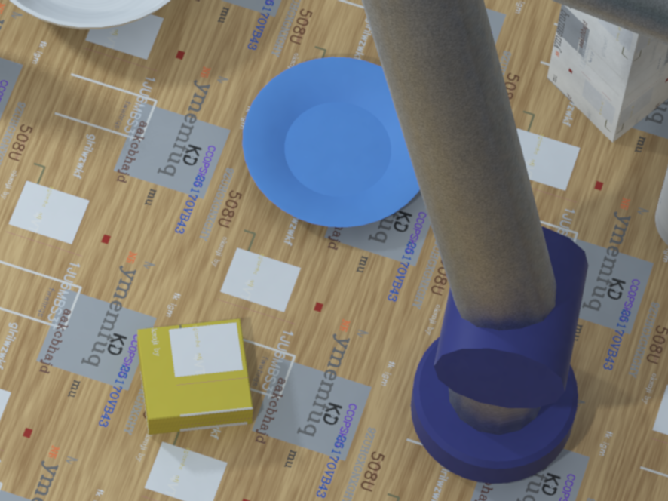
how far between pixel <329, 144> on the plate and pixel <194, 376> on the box 0.22 meters
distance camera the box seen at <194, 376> 2.62 meters
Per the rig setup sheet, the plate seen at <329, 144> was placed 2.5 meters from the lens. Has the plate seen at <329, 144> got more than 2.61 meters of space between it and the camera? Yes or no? no
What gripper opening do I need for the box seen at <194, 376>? 0.07 meters
